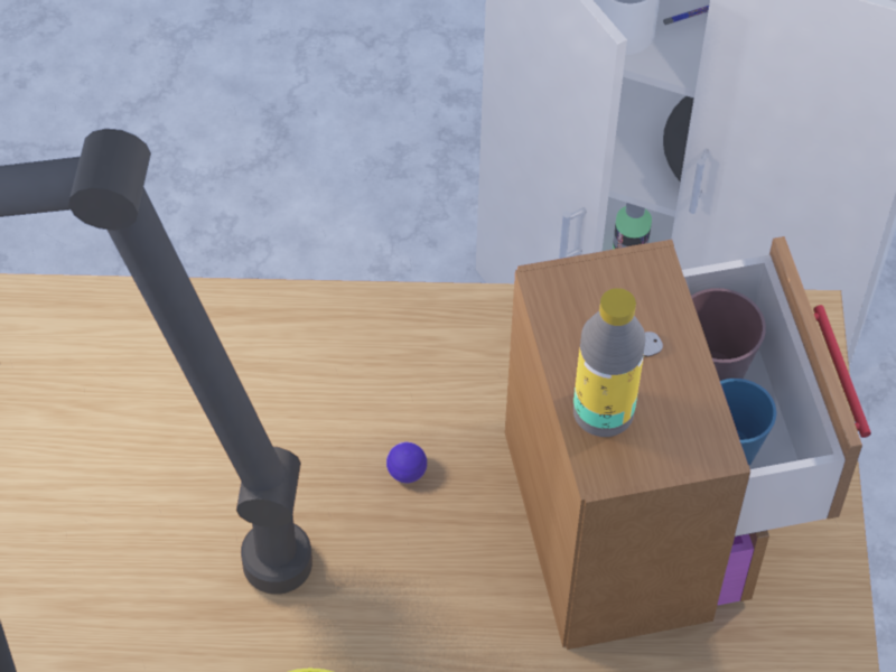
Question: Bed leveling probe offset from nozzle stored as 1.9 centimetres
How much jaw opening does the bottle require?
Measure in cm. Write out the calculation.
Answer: Distance from the camera ≈ 190.2 cm
Endpoints: (579, 357), (641, 367)
Apparent size = sqrt((641 - 579)^2 + (367 - 357)^2) = 63 px
Focal length ≈ 2200 px
Real size = distance from the camera * apparent size / focal length = 190.2 * 63 / 2200 = 5.4 cm
